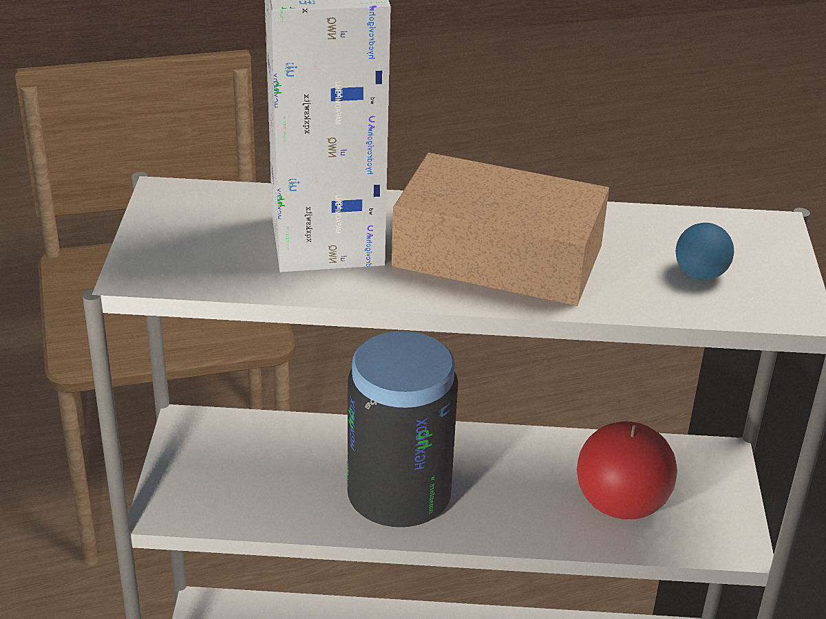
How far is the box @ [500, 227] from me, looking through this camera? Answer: 94.2 centimeters
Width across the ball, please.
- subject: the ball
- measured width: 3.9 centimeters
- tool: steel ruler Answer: 3.9 centimeters
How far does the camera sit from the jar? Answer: 103.3 centimeters
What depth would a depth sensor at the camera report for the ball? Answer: 96.1 centimeters
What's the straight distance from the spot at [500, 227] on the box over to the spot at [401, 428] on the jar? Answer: 18.1 centimeters
